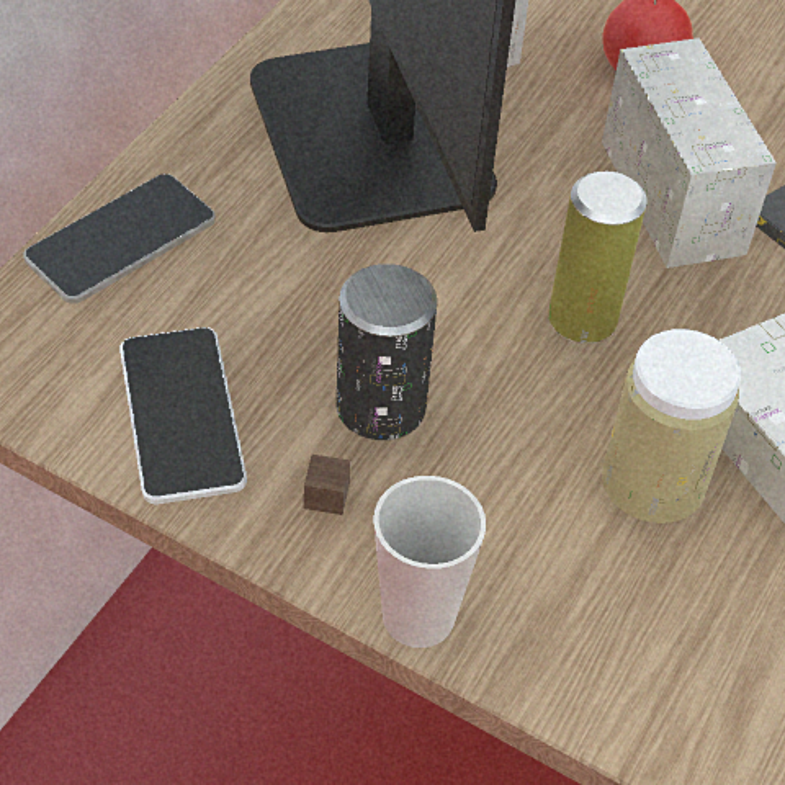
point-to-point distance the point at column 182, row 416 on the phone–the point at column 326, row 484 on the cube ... 129 mm
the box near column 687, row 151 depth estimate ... 1155 mm
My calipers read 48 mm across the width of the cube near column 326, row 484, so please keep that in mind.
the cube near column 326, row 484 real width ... 48 mm
